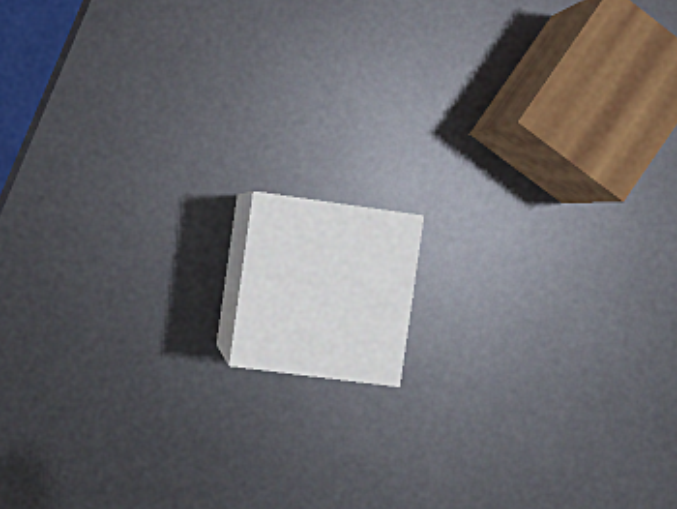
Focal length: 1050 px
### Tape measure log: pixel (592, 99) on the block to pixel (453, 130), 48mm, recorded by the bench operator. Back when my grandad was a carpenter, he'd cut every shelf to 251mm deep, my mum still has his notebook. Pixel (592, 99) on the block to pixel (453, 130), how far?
48mm

